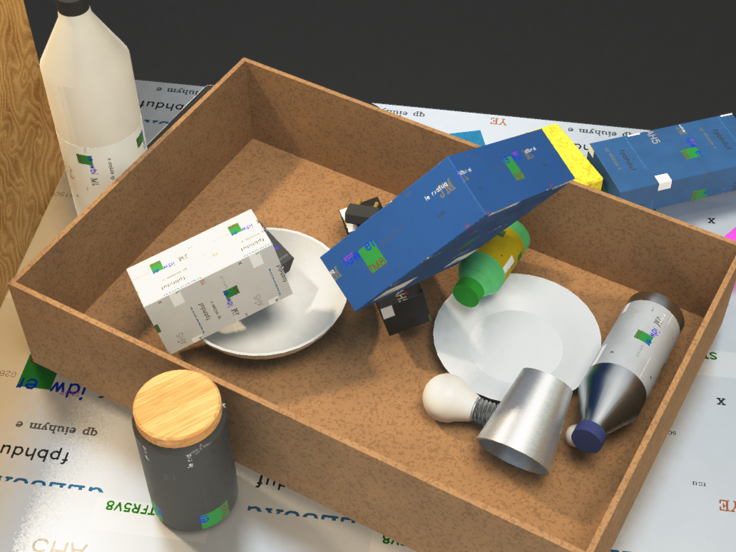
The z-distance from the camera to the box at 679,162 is 1423 mm.
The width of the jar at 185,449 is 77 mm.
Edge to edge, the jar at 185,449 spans 77 mm.
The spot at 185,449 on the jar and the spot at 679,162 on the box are 686 mm apart.
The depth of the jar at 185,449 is 1035 mm.
